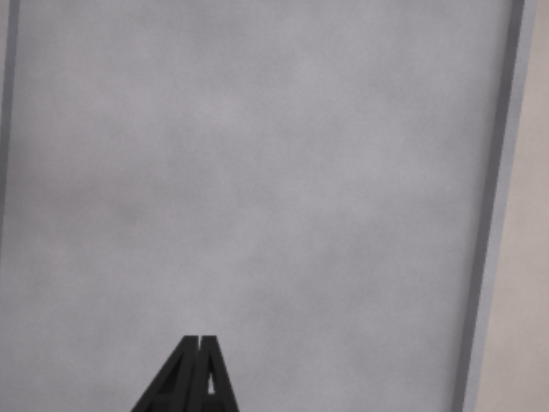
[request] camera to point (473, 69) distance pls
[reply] about 186 millimeters
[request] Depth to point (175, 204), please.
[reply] about 187 millimeters
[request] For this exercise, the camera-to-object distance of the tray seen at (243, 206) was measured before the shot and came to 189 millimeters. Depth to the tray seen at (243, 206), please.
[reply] 189 millimeters
